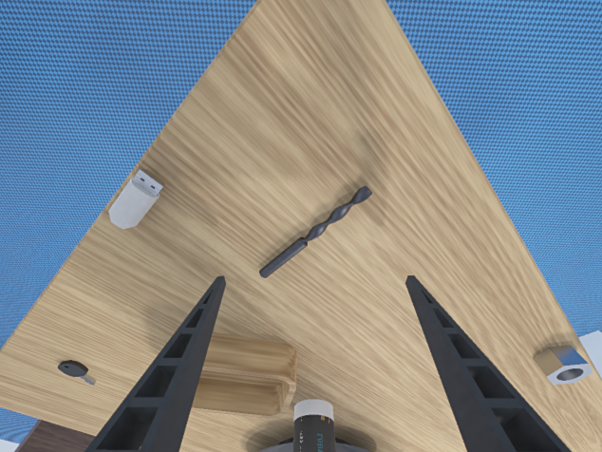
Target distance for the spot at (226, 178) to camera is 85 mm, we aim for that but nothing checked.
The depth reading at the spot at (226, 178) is 146 mm.
